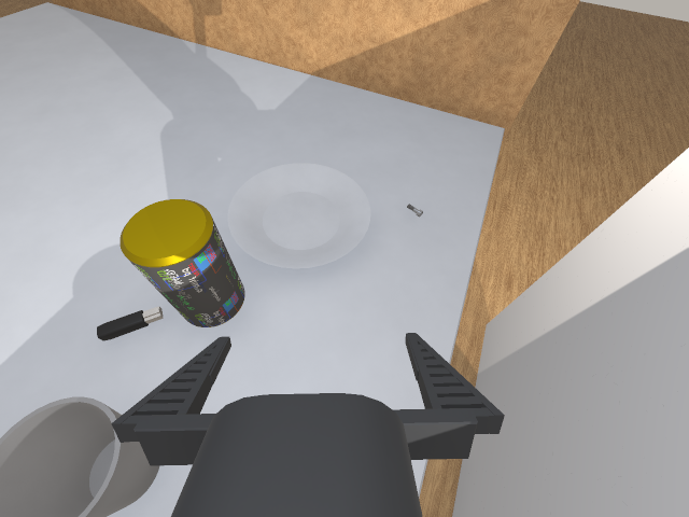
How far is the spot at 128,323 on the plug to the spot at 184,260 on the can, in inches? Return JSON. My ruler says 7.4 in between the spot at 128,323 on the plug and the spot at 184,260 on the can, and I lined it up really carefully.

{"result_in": 7.4}

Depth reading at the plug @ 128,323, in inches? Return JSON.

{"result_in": 15.9}

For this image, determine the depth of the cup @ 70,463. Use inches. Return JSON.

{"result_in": 12}

